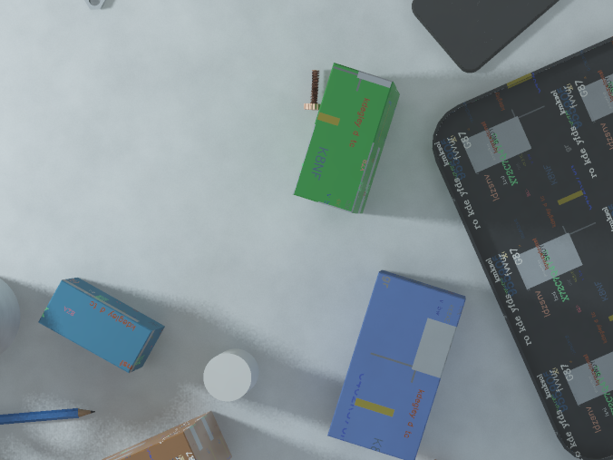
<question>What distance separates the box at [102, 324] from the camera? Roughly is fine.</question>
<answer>about 1.8 m</answer>
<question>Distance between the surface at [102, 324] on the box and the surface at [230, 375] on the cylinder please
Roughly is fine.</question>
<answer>about 0.1 m</answer>
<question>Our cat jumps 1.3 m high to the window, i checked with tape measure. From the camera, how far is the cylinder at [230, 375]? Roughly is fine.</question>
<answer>about 1.8 m</answer>
